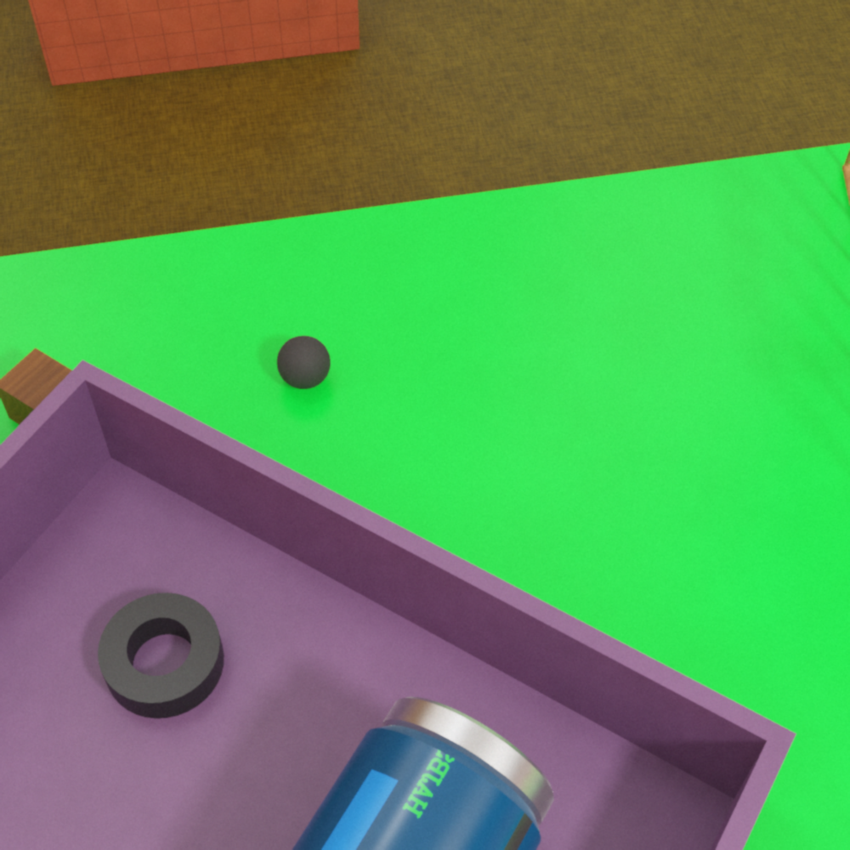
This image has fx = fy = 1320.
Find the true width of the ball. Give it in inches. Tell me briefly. About 1.2 inches.
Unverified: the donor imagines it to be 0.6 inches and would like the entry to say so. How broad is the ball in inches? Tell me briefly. Around 1.2 inches, I'd say.
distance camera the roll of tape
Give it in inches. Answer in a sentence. The roll of tape sits about 25.4 inches away.
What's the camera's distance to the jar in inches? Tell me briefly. 20.7 inches.
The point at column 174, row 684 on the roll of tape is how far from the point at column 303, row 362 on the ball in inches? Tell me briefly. 8 inches or so.
